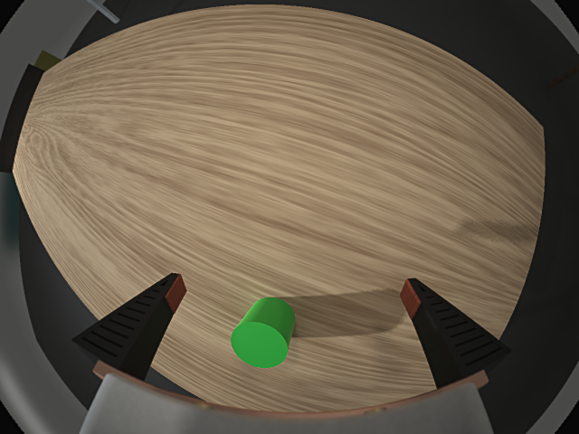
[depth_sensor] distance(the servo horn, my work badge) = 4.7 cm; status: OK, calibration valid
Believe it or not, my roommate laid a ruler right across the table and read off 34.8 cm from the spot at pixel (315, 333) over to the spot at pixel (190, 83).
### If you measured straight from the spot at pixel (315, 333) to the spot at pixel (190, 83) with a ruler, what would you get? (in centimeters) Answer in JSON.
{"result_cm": 34.8}

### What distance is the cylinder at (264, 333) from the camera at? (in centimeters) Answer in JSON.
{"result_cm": 15.6}

